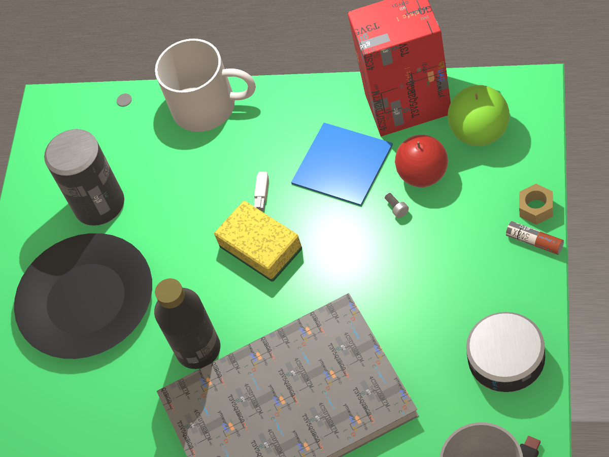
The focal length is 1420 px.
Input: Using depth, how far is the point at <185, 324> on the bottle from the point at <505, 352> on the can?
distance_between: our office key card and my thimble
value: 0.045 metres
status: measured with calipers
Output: Approximately 0.35 metres
